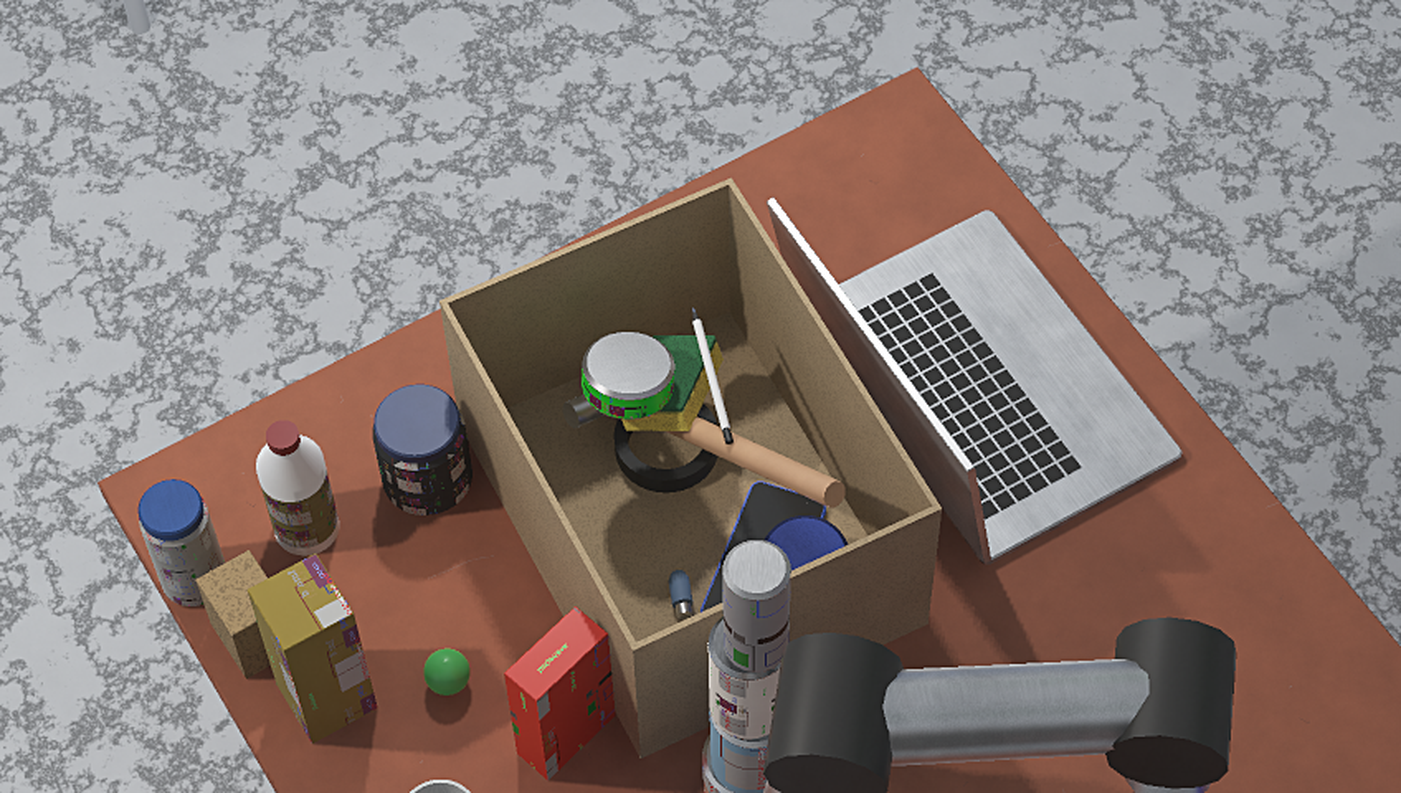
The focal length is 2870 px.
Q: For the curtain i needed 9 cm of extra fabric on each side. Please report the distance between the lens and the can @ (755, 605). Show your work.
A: Actual size ≈ 5.0 cm
Edges: (724, 606), (788, 606)
Apparent size = 788 − 724 = 64 px
Depth = focal length × actual size / apparent size = 2870 × 5.0 / 64 = 224.2 cm
